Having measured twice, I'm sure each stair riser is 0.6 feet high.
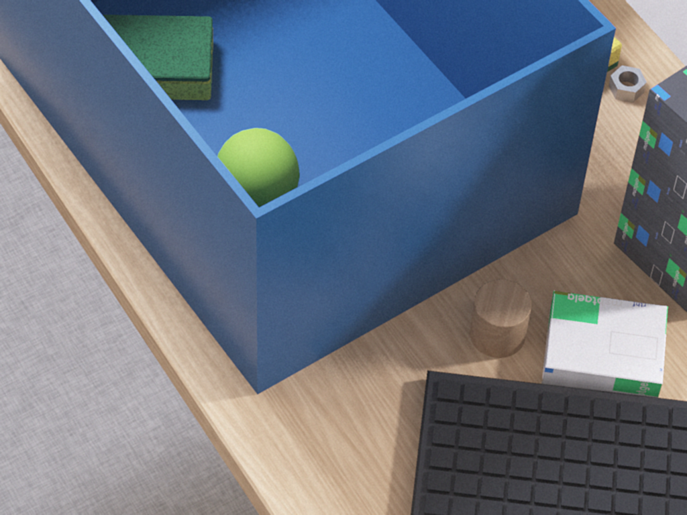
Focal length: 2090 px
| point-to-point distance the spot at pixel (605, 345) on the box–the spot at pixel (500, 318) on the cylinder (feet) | 0.3 |
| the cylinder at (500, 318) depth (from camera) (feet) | 5 |
